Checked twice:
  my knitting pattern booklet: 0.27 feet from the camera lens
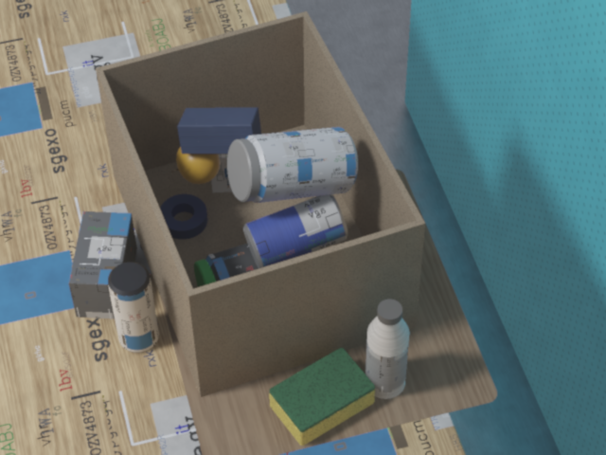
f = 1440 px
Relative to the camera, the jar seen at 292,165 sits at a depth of 5.8 feet.
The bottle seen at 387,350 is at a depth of 5.7 feet.
